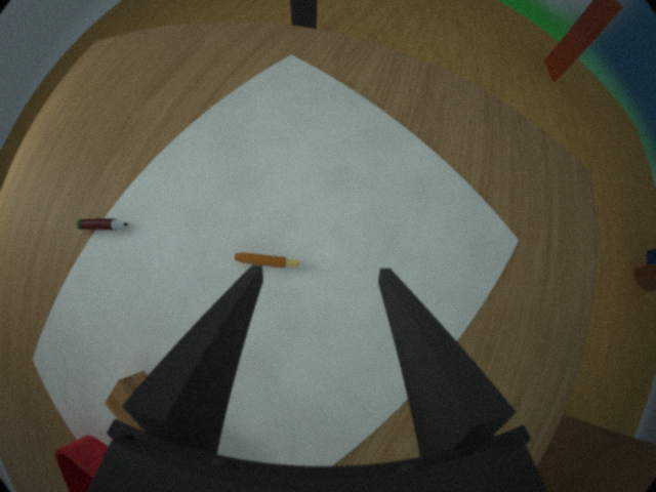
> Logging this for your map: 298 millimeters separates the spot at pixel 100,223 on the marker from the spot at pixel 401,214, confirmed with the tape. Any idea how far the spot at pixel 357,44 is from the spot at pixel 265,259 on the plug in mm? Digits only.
299
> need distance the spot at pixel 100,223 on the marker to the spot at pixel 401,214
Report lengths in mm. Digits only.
298
